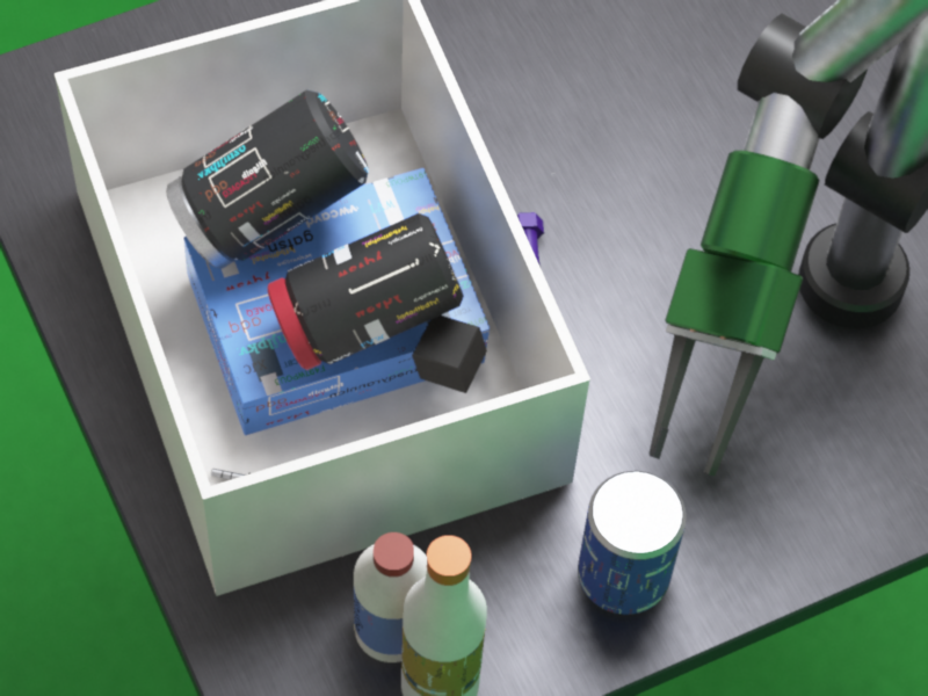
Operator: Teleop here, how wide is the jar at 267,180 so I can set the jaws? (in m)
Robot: 0.09 m
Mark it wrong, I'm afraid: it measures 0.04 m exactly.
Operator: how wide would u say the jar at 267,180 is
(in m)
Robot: 0.04 m
